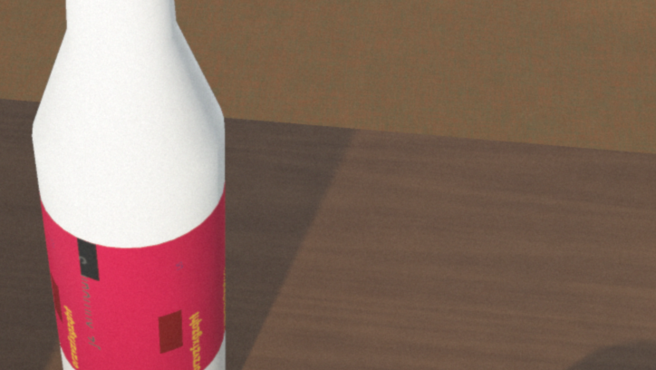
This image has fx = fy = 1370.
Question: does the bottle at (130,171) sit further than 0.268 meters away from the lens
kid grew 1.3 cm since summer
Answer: Yes

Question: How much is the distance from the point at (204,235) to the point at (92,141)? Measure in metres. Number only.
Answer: 0.055

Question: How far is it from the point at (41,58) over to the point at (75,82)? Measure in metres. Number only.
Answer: 1.53

